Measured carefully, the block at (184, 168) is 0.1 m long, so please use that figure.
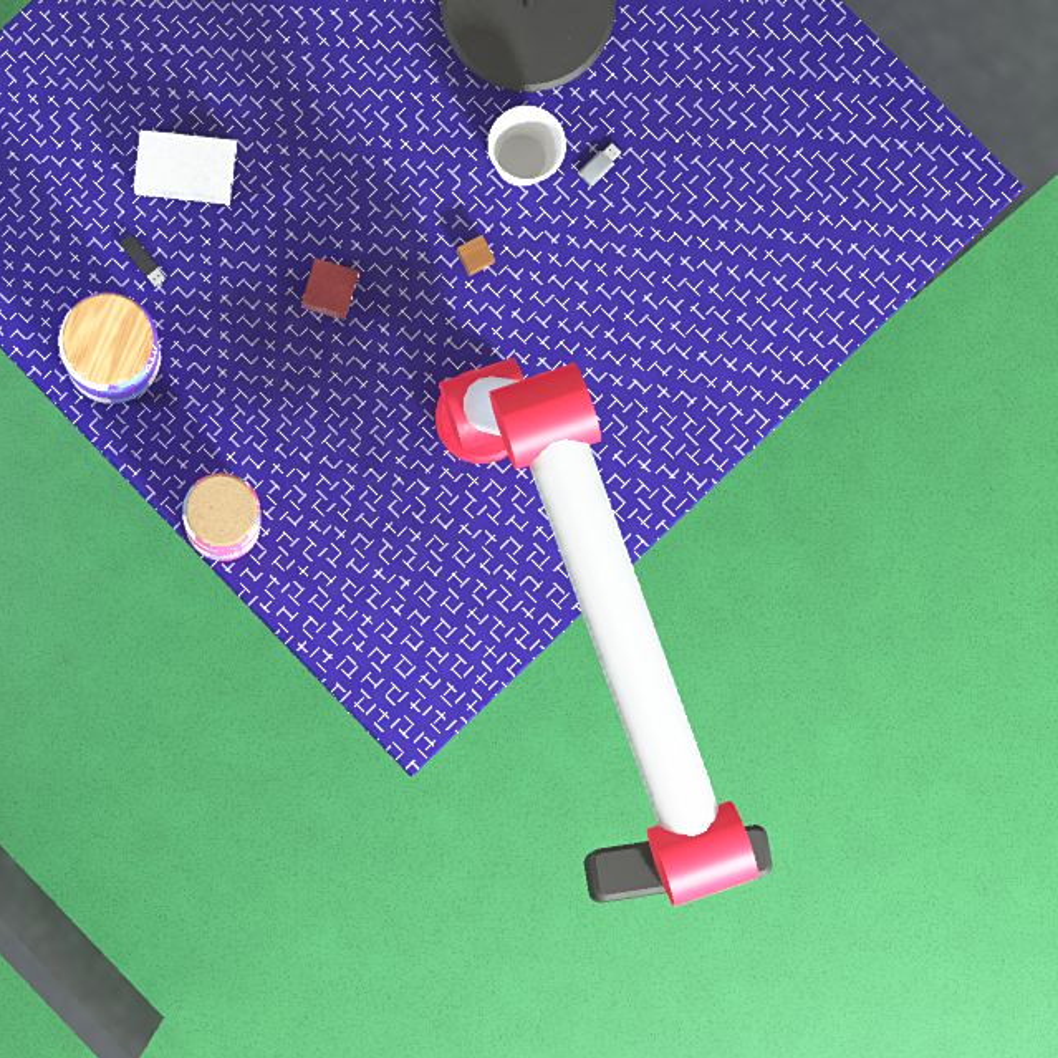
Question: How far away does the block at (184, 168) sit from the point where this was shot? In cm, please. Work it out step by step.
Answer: True size = 10.0 cm (given)
Endpoints: (138, 162), (232, 172)
Apparent size = sqrt((232 - 138)**2 + (172 - 162)**2) = 95 px
Focal length ~ 4220 px
Distance = focal length * true size / apparent size = 4220 * 10.0 / 95 = 444.2 cm
